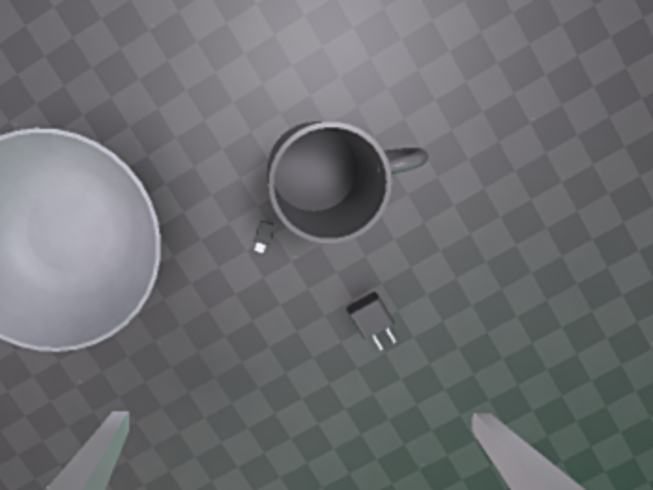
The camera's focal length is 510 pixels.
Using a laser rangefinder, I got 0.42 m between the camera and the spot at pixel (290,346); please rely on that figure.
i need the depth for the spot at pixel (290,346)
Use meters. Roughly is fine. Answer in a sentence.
Measured from the camera, the spot at pixel (290,346) is 0.42 m away.

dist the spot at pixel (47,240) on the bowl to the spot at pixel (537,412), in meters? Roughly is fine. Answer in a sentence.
The segment joining the spot at pixel (47,240) on the bowl and the spot at pixel (537,412) has a length of 0.42 m.

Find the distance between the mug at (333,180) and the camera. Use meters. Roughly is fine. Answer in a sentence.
The distance between the lens and the mug at (333,180) is 0.39 m.

